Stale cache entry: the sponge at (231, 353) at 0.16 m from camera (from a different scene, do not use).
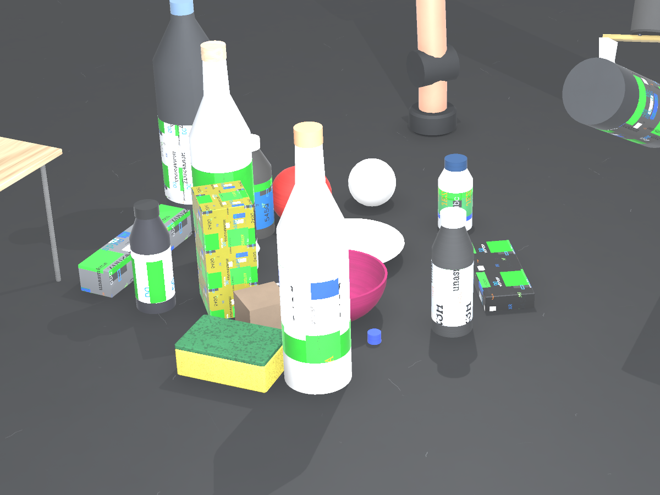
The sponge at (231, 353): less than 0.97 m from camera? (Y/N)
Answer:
N
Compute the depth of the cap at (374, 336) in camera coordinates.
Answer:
1.59 m
